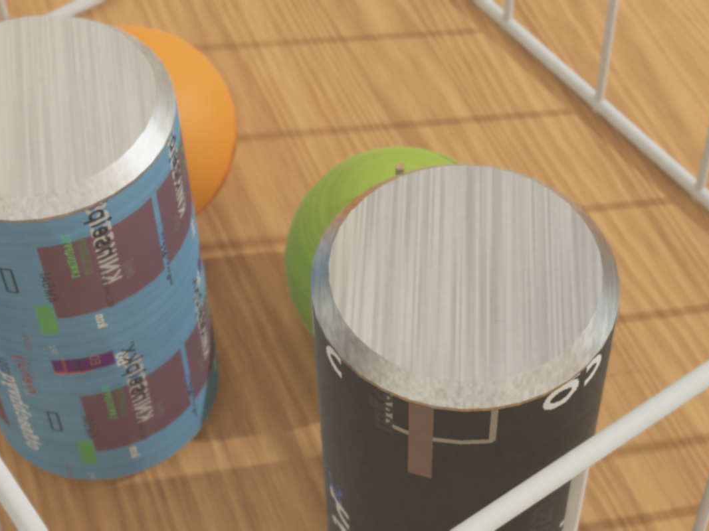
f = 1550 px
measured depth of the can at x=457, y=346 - 12.4 inches
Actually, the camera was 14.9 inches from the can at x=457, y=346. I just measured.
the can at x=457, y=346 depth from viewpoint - 14.9 inches
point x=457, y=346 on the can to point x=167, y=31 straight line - 12.8 inches
